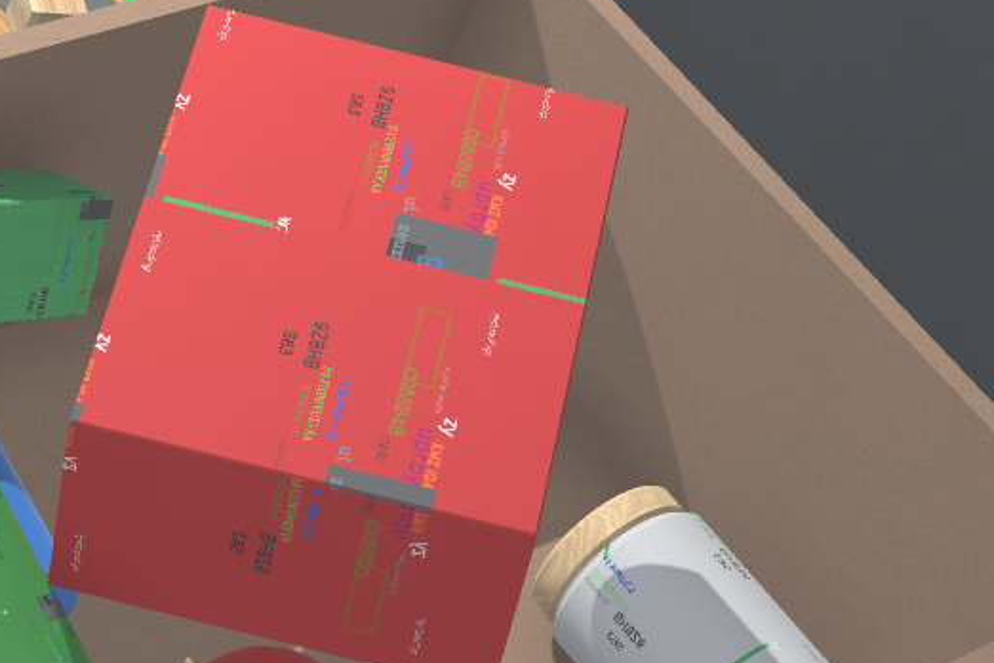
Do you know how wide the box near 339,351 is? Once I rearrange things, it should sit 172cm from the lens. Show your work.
Distance ≈ 128.1 cm
Edges: (113, 291), (564, 401)
Apparent span = √((564 - 113)² + (401 - 291)²) = 464 px
Focal length ≈ 3770 px
True span = distance · apparent span / focal length = 128.1 · 464 / 3770 = 15.8 cm
